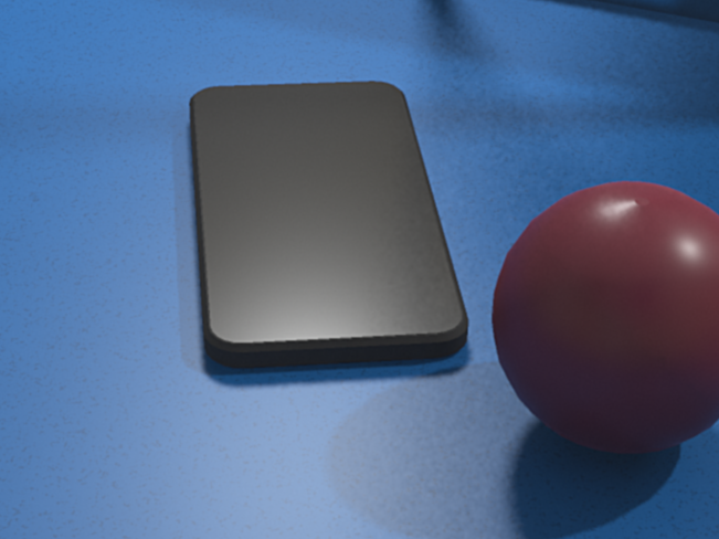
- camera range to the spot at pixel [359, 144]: 54.4cm
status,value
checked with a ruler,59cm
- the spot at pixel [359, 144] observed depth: 59cm
